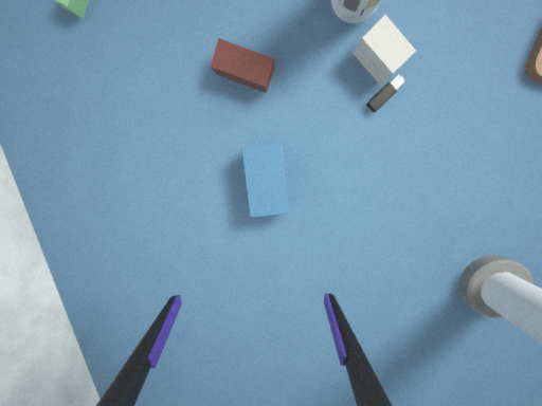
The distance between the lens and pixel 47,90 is 0.345 meters.
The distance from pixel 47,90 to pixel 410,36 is 0.505 meters.
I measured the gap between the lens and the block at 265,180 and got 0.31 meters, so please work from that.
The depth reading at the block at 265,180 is 0.31 meters.
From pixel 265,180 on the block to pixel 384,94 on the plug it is 0.191 meters.
